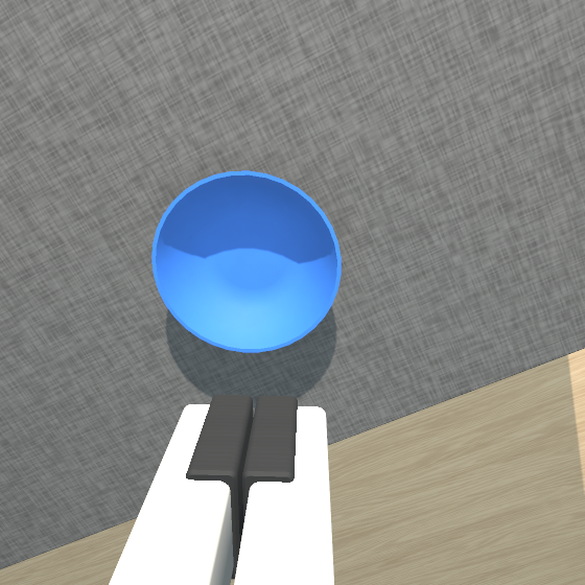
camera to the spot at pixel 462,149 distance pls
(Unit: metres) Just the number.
0.404
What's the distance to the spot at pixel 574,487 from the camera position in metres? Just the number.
1.598
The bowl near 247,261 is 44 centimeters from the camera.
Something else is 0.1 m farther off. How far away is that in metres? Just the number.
0.54
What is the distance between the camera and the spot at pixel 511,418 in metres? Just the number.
1.524
